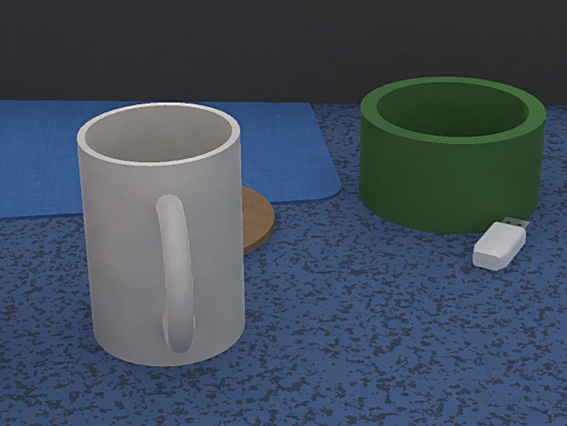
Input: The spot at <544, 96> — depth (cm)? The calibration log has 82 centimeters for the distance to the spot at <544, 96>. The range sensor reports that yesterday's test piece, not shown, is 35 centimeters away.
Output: 82 centimeters
